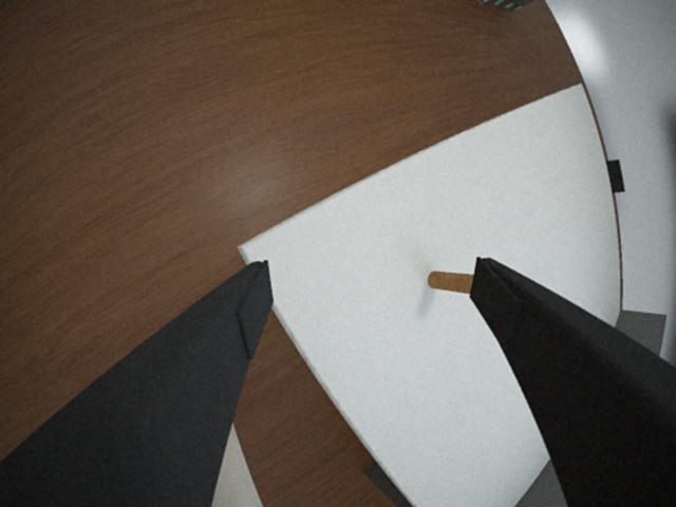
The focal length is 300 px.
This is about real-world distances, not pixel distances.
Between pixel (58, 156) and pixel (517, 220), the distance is 116.2 cm.
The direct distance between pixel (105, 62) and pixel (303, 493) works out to 172.3 cm.
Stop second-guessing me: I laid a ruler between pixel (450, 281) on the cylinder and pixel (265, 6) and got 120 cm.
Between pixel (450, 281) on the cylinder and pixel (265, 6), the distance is 120 cm.
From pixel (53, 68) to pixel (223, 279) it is 97.9 cm.
